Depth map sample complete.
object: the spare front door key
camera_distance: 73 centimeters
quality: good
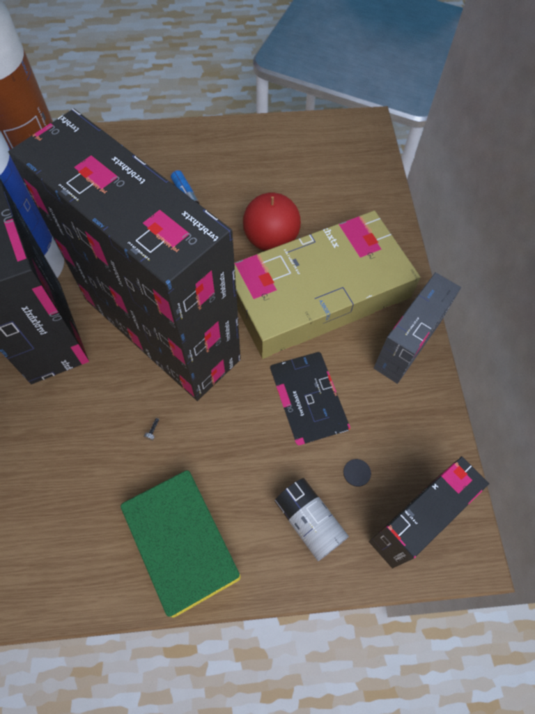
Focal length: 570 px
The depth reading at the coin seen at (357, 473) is 51.4 centimeters.
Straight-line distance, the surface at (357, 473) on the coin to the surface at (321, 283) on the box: 18.4 centimeters.
